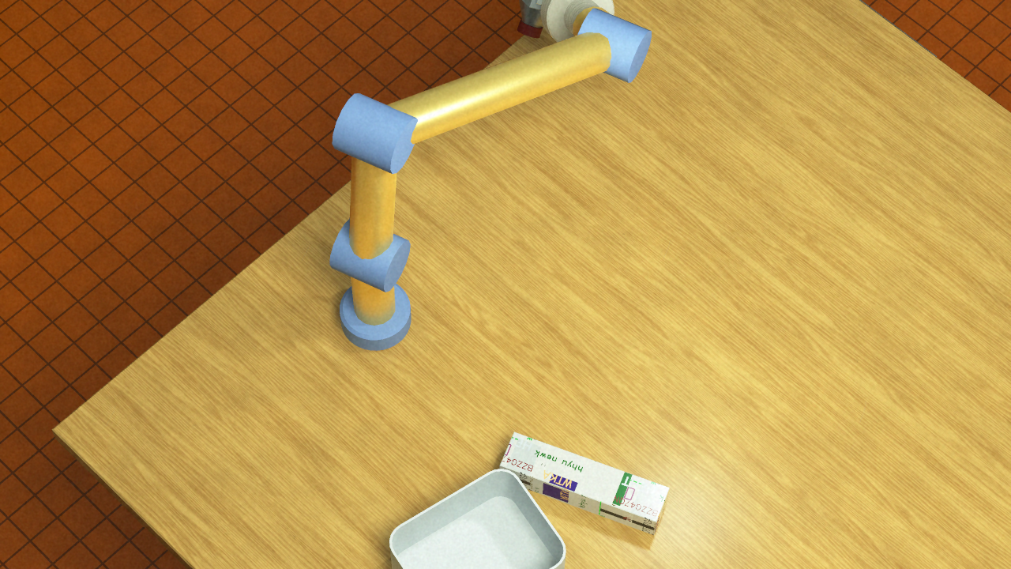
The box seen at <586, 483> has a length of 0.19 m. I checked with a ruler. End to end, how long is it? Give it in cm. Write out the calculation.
Actual size ≈ 19.0 cm (your figure)
Answer: 19.0 cm
